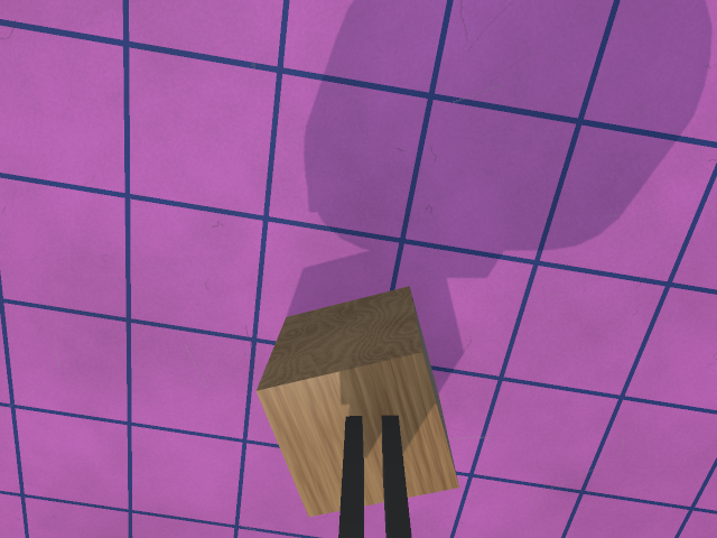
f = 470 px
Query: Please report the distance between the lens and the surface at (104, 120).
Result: 5.2 inches
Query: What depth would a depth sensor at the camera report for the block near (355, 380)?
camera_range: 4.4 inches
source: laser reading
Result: 4.4 inches
